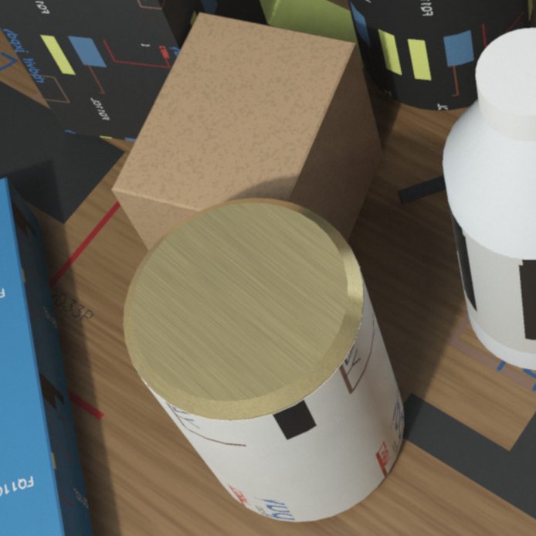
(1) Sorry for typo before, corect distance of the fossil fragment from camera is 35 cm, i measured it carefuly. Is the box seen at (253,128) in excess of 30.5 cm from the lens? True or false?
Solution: true
